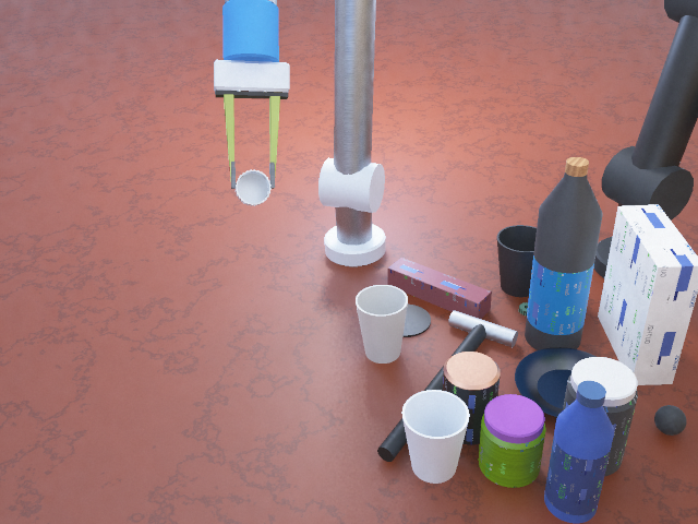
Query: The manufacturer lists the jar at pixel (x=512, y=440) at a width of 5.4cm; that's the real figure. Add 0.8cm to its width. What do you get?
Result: 6.2cm.
